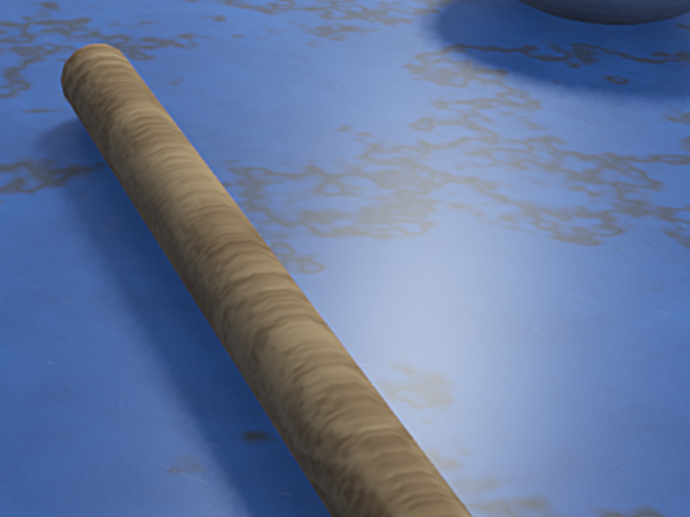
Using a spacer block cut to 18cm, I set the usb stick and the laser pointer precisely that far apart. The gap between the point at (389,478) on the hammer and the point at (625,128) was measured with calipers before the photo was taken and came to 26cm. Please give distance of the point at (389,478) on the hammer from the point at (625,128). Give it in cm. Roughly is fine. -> 26cm
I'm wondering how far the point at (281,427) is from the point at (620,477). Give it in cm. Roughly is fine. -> 7cm
